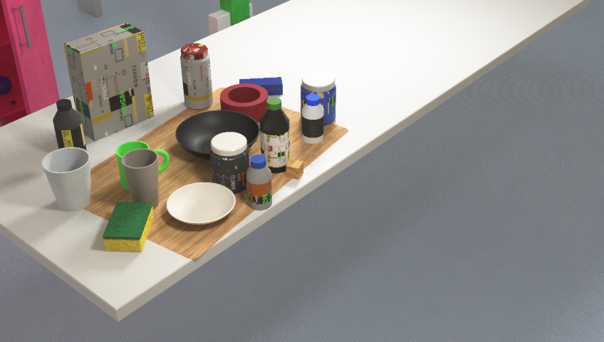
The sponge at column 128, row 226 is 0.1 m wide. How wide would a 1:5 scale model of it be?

0.02 m

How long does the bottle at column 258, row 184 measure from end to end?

approximately 0.14 m

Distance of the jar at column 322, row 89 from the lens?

approximately 2.3 m

